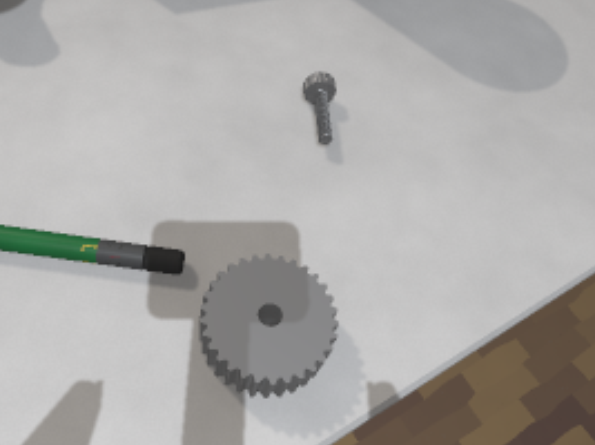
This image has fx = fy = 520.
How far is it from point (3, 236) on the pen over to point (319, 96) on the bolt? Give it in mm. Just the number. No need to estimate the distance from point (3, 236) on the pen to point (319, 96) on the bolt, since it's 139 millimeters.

139

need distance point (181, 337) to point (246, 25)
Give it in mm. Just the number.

166

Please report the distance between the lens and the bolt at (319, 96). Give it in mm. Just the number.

232

